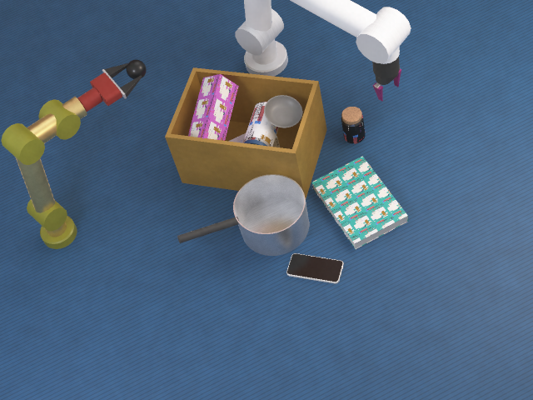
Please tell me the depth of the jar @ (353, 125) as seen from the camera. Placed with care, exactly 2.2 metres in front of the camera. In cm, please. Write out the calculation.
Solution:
Depth = 220.0 cm (from the question)
Answer: 220.0 cm
